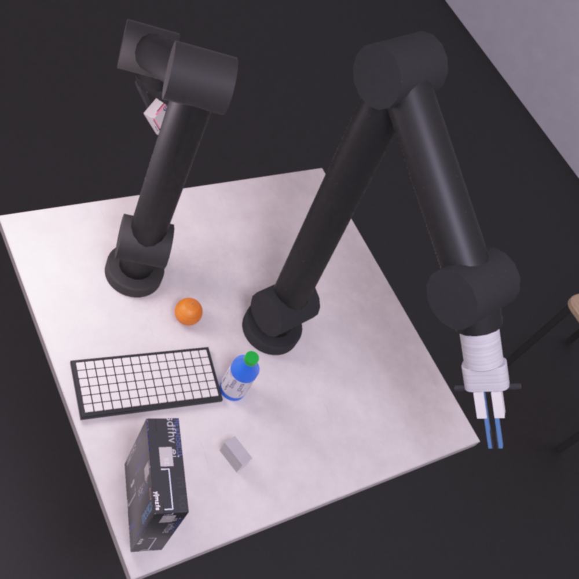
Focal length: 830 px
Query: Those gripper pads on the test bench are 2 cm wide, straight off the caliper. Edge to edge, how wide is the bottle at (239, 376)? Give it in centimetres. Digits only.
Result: 6
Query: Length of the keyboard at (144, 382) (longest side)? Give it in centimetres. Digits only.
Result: 30
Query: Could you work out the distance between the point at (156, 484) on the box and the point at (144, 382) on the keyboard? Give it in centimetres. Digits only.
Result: 36
